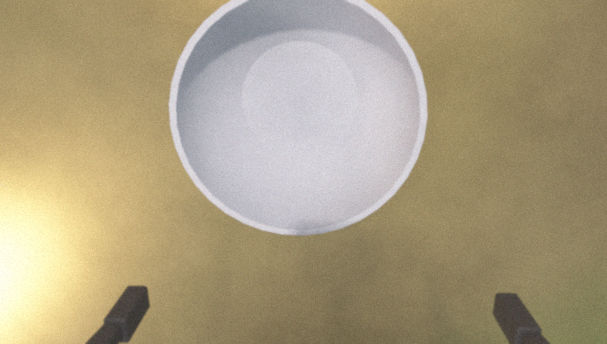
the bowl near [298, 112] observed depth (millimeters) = 240
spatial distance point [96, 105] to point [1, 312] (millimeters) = 162
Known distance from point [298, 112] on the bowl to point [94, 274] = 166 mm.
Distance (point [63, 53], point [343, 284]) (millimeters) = 206
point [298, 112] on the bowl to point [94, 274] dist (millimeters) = 166
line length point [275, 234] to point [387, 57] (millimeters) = 123
